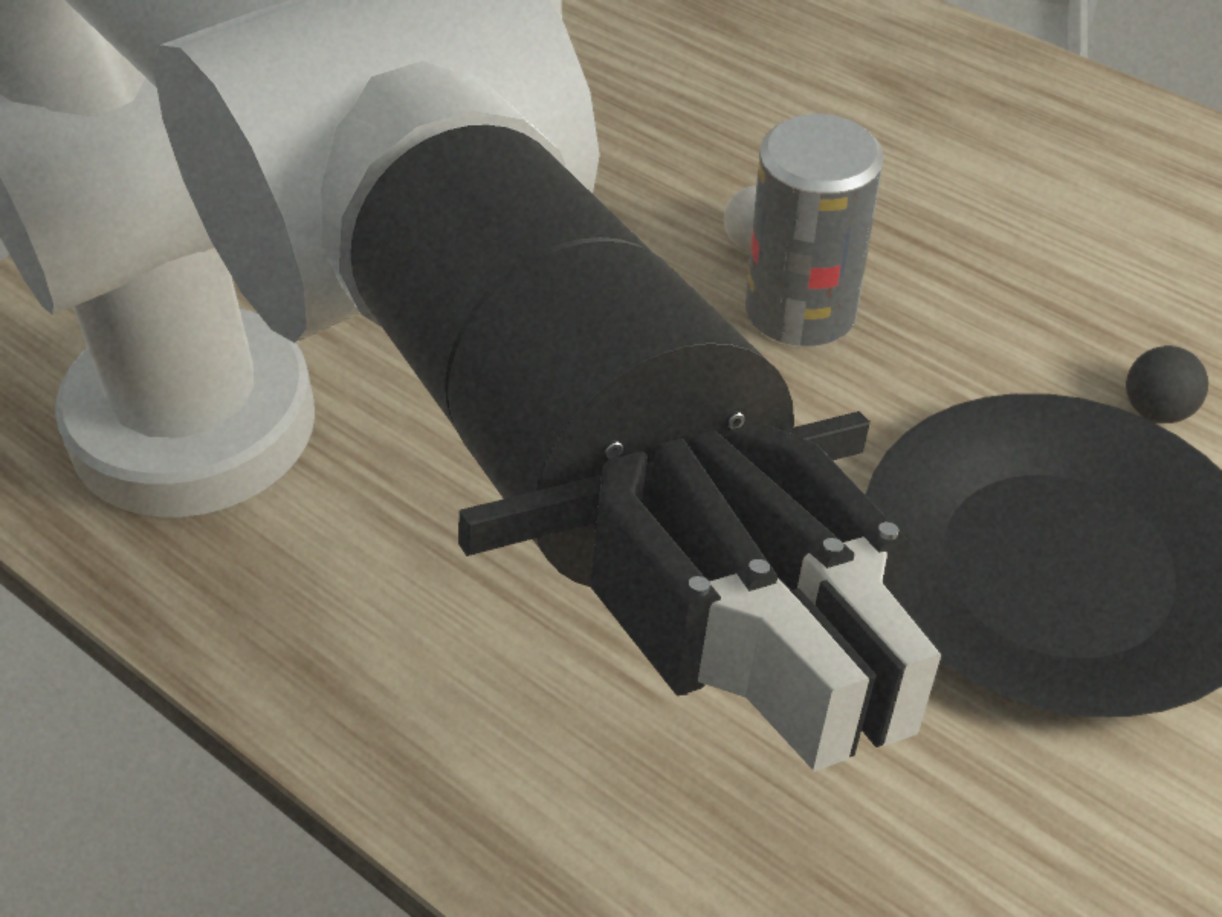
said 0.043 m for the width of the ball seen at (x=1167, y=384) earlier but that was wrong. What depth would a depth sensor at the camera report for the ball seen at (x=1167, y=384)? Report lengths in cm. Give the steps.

Real size: about 4.1 cm
Opposite edges: (1126, 384), (1207, 384)
Size in pixels = 1207 - 1126 = 81 px
Focal length: about 1530 px
Distance from the camera = focal length * real size / size in pixels = 1530 * 4.1 / 81 = 77.4 cm
